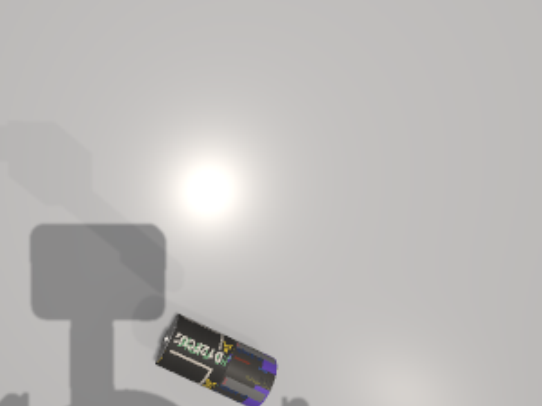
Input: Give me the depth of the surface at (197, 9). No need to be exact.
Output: 21cm.
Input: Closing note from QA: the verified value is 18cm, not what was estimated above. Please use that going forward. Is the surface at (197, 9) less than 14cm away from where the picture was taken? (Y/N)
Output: N.
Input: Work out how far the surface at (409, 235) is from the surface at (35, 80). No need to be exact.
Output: 16cm.
